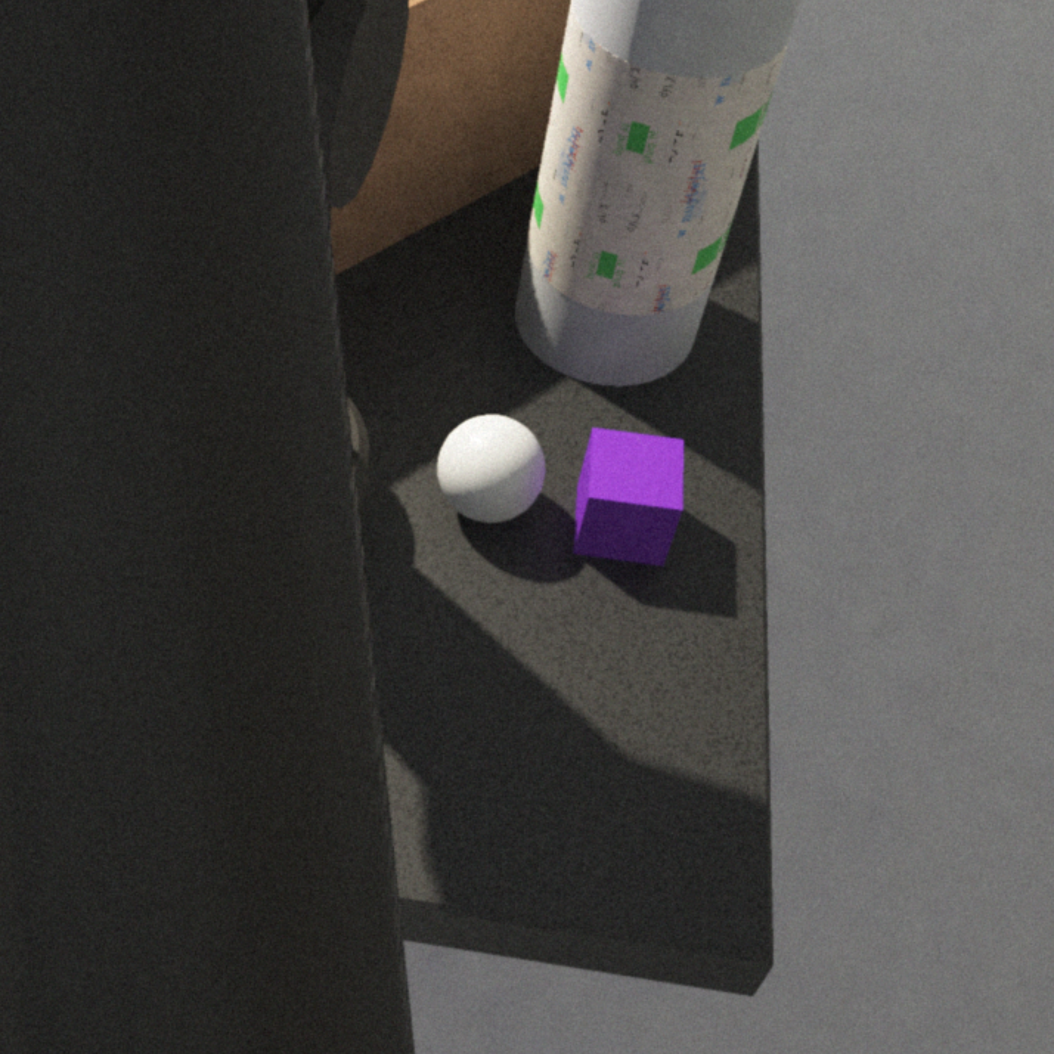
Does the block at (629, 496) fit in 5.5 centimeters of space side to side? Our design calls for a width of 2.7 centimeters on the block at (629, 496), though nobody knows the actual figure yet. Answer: Yes.
